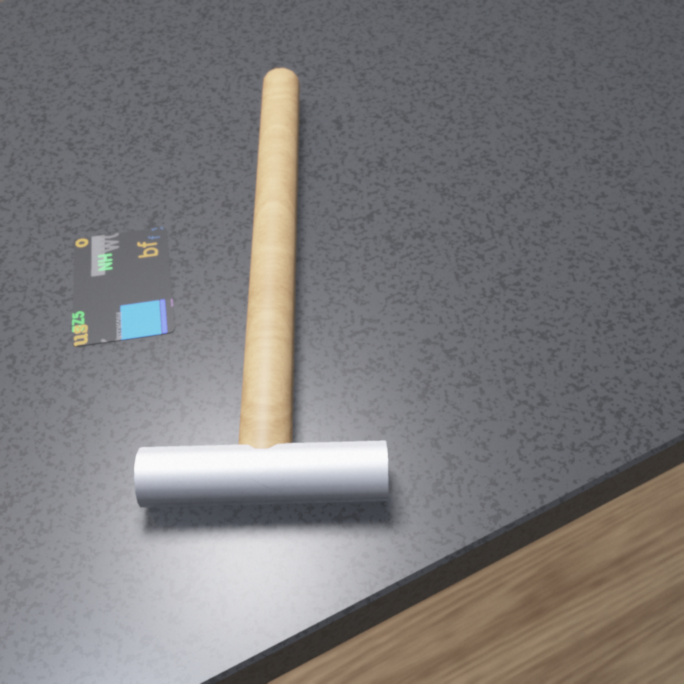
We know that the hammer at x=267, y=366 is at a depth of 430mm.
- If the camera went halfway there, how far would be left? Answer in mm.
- 215 mm
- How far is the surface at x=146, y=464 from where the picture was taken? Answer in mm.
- 393 mm
